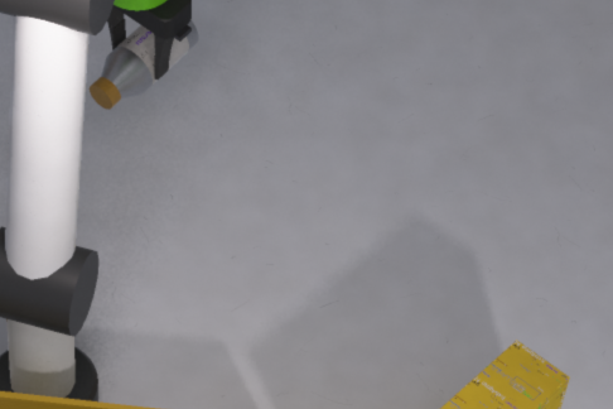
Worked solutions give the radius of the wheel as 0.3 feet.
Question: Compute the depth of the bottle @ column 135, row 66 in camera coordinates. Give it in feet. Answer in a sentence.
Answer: It's roughly 6.1 feet from the lens.

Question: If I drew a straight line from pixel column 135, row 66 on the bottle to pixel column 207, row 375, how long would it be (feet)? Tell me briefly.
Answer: Around 1 foot.

